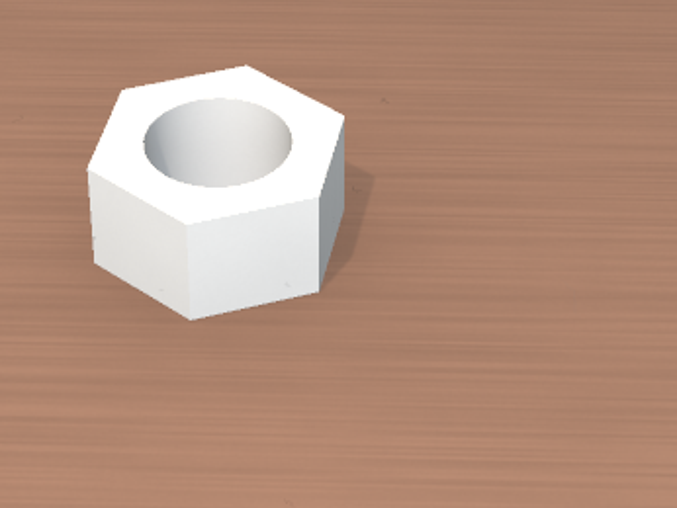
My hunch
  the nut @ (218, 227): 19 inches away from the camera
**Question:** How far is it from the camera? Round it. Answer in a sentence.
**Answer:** The camera is separated from the nut @ (218, 227) by 15 inches.

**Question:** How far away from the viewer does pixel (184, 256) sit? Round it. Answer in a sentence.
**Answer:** The depth of pixel (184, 256) is 15 inches.

